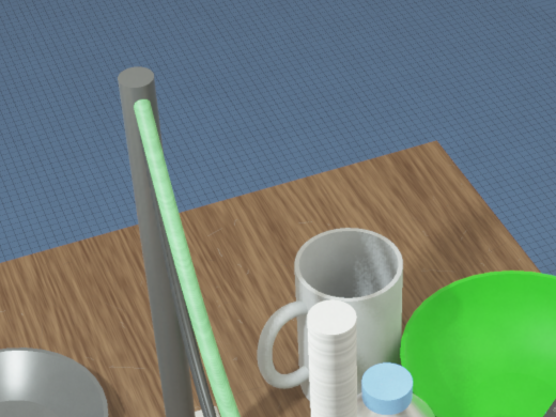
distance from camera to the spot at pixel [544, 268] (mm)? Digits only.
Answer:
2025
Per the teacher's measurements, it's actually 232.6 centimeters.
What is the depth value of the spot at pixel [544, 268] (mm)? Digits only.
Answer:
2326
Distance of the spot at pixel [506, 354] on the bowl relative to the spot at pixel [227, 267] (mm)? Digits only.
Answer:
267
